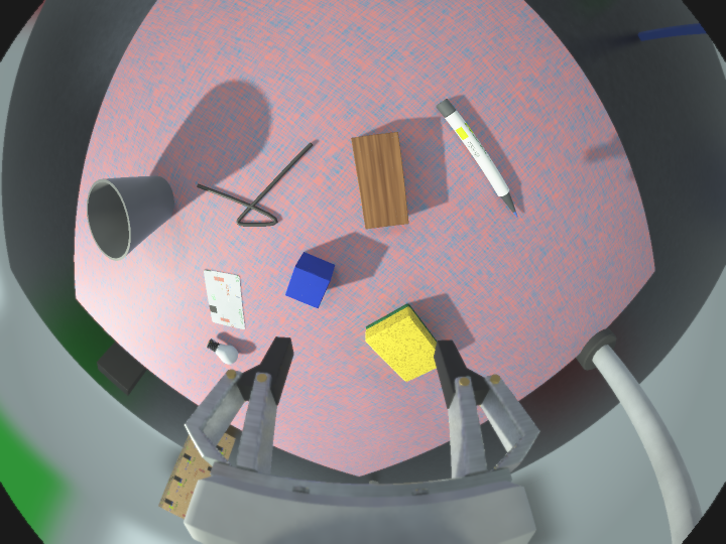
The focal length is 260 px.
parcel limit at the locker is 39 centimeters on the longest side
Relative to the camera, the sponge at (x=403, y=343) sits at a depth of 29.5 centimeters.
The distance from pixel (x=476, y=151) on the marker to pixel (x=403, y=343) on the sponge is 22.2 centimeters.
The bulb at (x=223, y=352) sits 32.5 centimeters from the camera.
